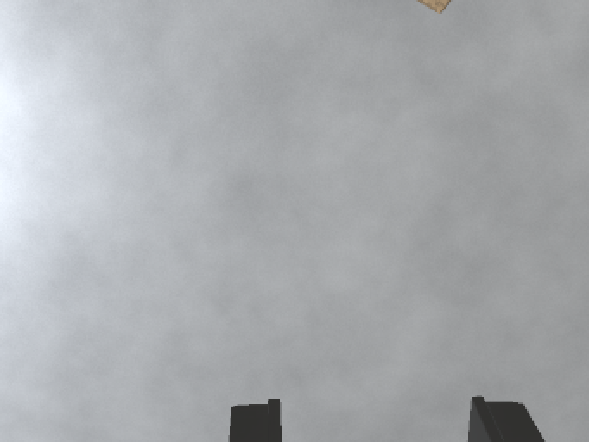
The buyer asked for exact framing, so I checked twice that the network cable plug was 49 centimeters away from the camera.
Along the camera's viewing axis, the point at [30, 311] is 37 centimeters out.
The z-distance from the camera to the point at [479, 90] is 34 centimeters.
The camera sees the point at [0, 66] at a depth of 33 centimeters.
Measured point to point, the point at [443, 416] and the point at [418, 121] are 16 centimeters apart.
